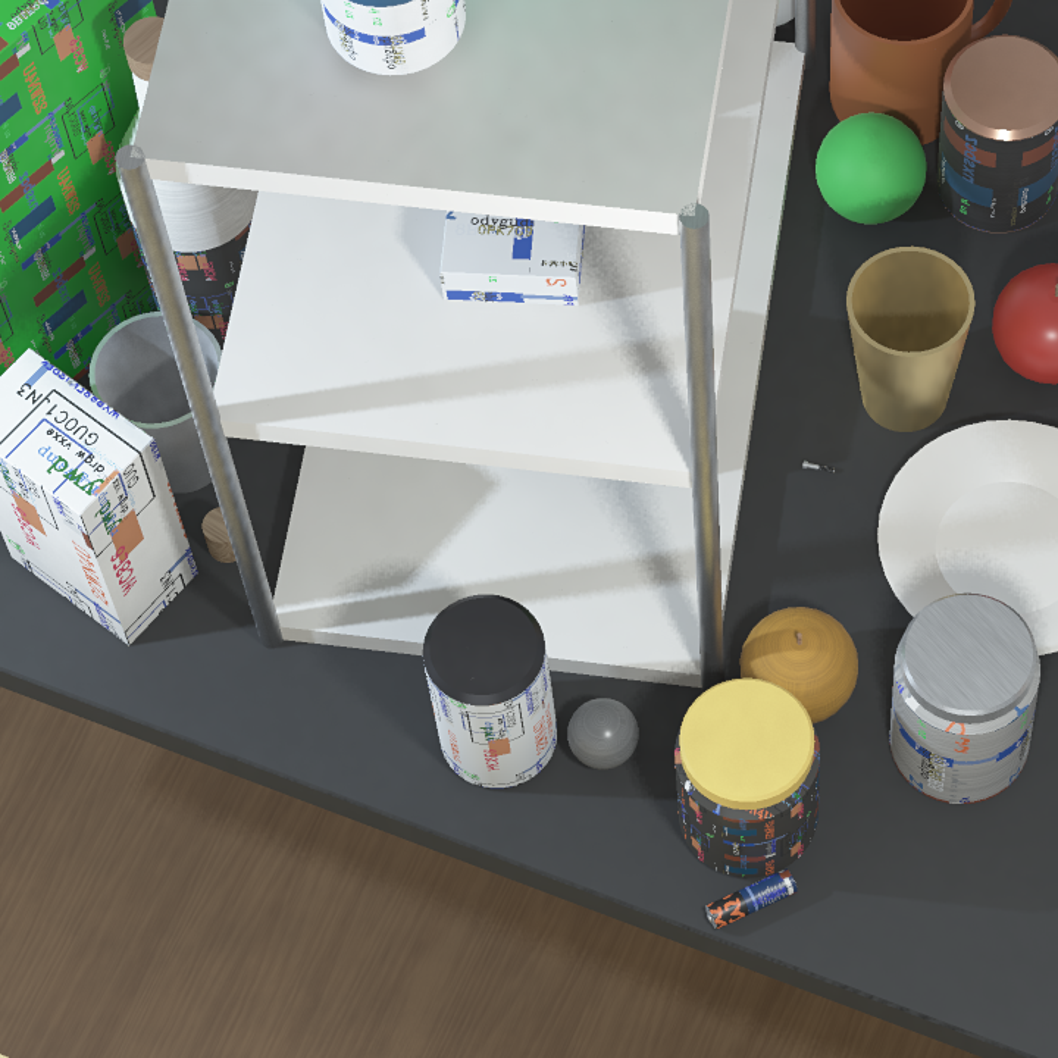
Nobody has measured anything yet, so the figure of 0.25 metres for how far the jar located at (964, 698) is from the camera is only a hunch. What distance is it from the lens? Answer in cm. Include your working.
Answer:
True size ≈ 7.6 cm
Endpoints: (892, 693), (1034, 703)
Size in the image = √((1034 − 892)² + (703 − 693)²) = 142 px
Focal length ≈ 3600 px
Depth = focal length × true size / size in the image = 3600 × 7.6 / 142 = 192.7 cm
